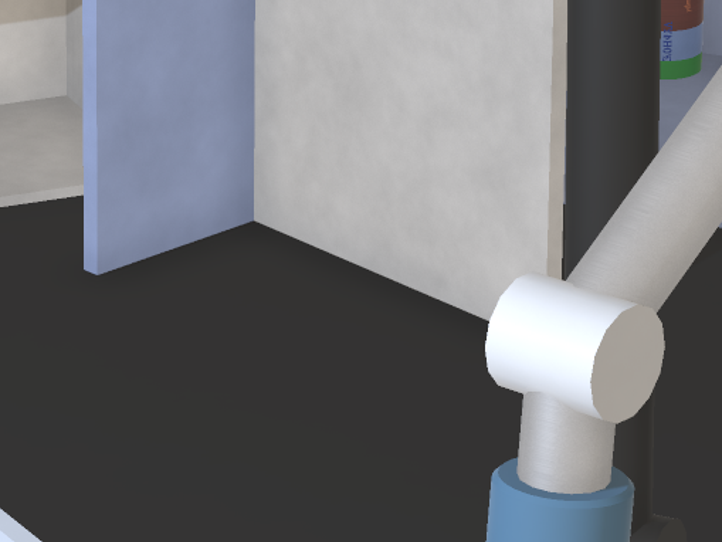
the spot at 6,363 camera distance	4.06 meters
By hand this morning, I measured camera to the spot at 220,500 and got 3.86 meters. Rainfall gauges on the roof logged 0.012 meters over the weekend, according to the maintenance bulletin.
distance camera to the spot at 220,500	3.86 meters
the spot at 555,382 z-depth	3.01 meters
